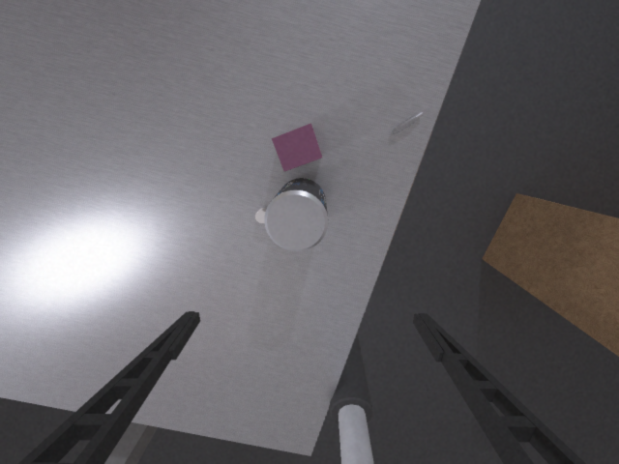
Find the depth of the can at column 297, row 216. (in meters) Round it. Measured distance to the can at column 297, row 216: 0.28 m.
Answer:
0.28 m
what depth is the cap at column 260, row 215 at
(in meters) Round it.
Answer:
0.38 m
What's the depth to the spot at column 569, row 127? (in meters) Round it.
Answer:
1.15 m
